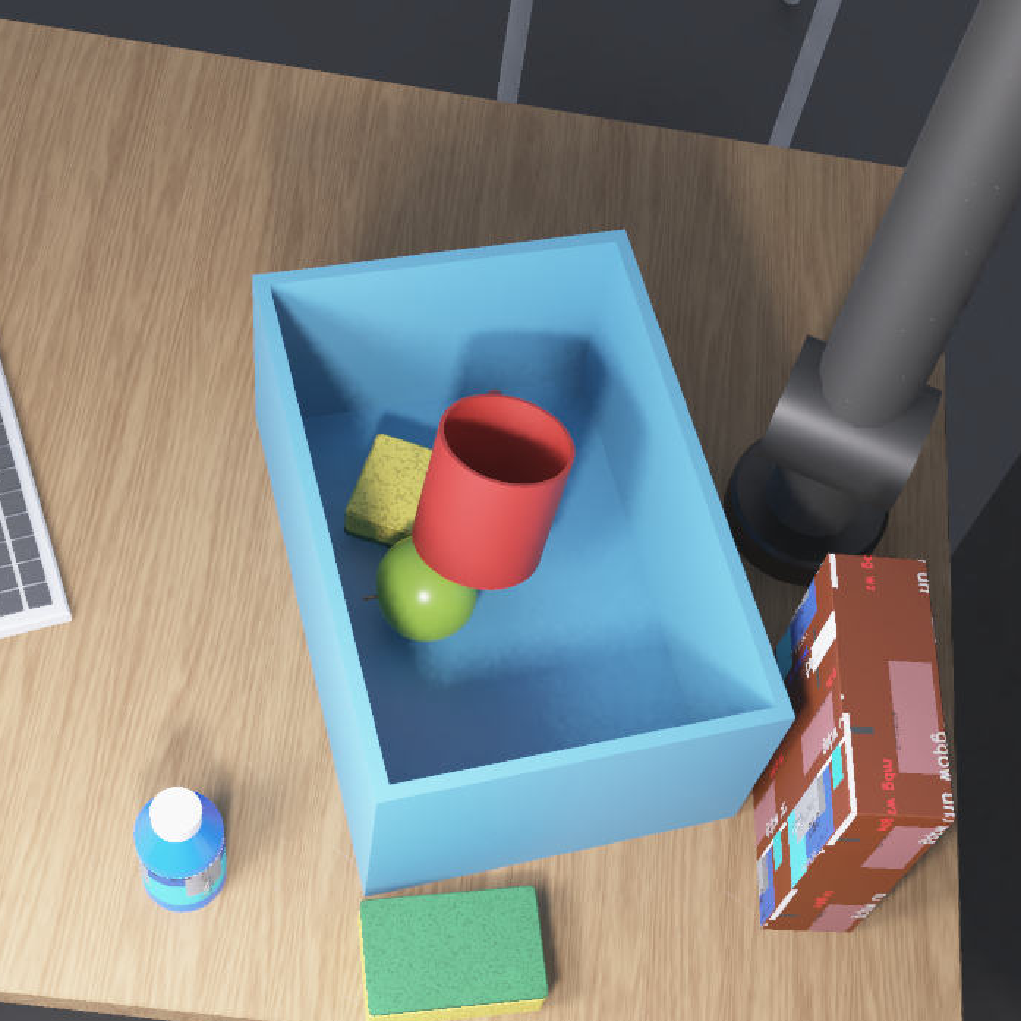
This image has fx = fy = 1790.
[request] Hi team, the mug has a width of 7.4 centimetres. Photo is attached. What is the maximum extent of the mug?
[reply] 11.1 centimetres.
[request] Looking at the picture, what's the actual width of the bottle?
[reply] 4.3 centimetres
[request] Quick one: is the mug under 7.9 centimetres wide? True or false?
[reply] true
